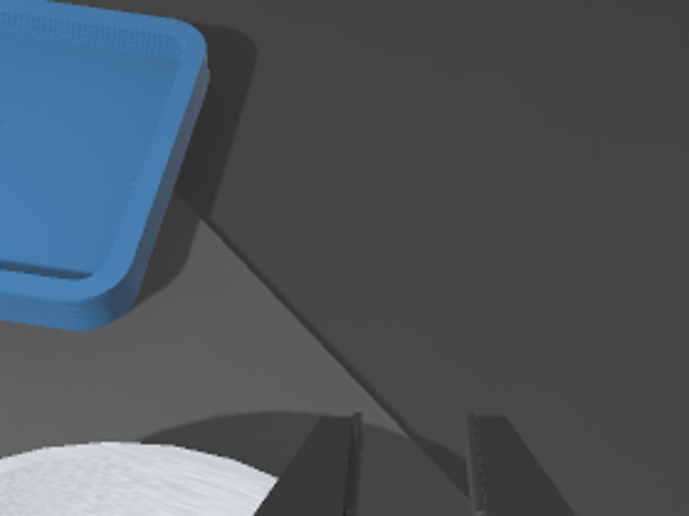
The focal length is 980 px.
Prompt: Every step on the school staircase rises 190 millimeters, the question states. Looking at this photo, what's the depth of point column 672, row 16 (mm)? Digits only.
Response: 368

